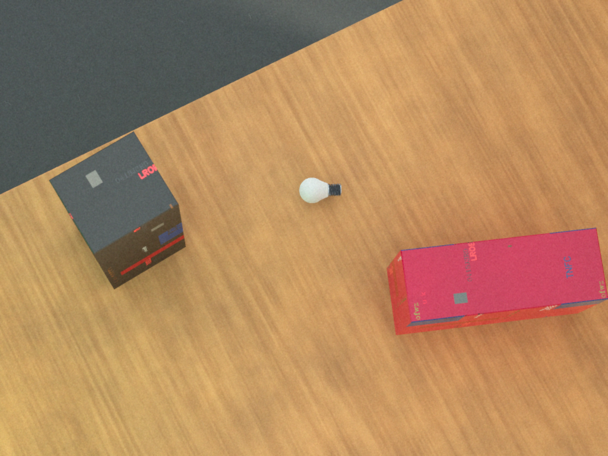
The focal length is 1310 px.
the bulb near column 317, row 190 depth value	116.2 centimetres
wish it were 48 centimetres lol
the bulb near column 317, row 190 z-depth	116.2 centimetres
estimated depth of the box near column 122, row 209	98.2 centimetres
